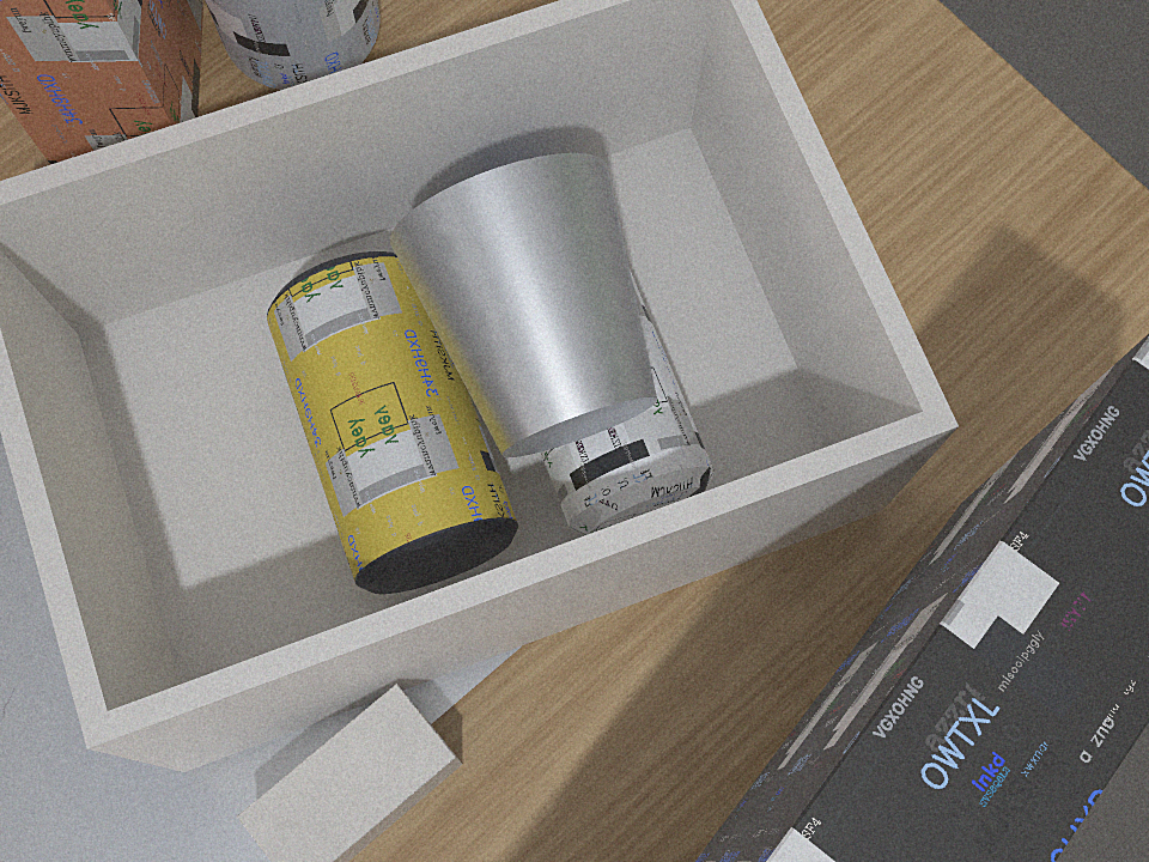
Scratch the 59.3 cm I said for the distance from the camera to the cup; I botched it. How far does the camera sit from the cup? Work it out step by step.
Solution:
Physical size ≈ 7.0 cm
Opposite edges: (439, 336), (630, 273)
Size in the image = sqrt((630 - 439)^2 + (336 - 273)^2) = 201 px
Focal length ≈ 1430 px
Depth = focal length * physical size / size in the image = 1430 * 7.0 / 201 = 49.8 cm
